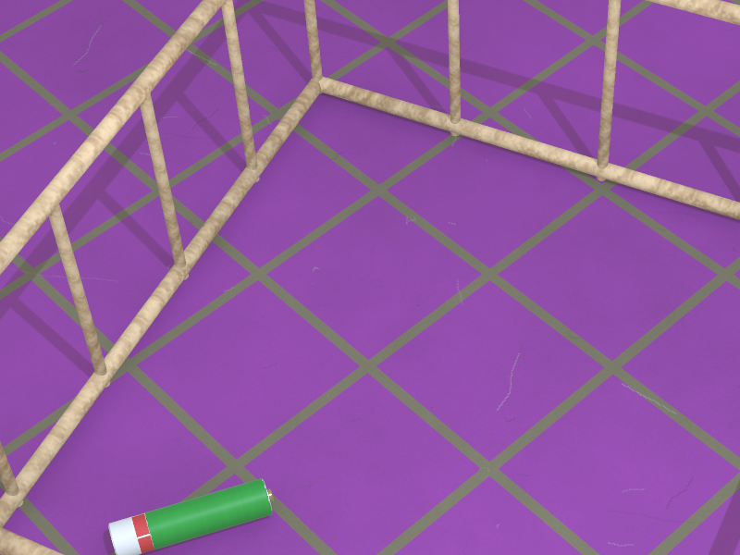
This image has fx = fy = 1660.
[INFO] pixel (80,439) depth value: 48.1 cm.
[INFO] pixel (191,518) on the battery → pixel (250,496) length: 1.7 cm.
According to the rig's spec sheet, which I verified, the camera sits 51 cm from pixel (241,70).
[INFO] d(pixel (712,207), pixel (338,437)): 14.3 cm.
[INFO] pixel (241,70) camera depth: 51 cm.
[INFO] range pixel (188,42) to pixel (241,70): 4.1 cm.
